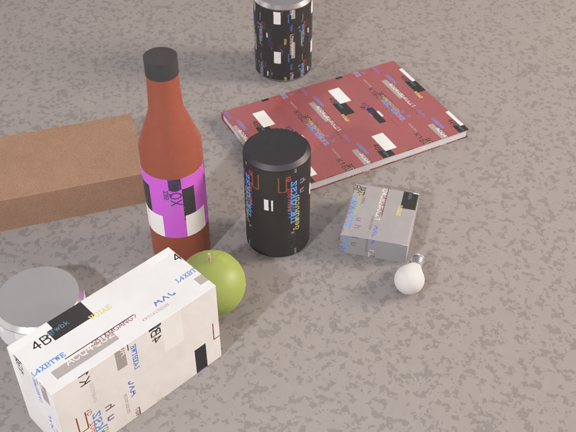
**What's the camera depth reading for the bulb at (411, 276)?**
87.2 cm.

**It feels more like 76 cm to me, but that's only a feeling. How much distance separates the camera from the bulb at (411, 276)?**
87.2 cm.

